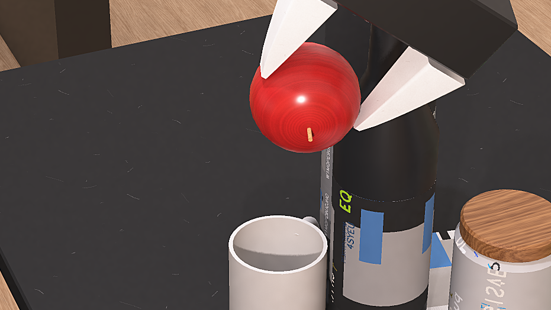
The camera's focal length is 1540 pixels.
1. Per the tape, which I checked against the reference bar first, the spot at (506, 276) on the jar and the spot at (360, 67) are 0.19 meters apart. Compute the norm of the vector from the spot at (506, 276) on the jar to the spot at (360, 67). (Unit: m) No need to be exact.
0.19 meters
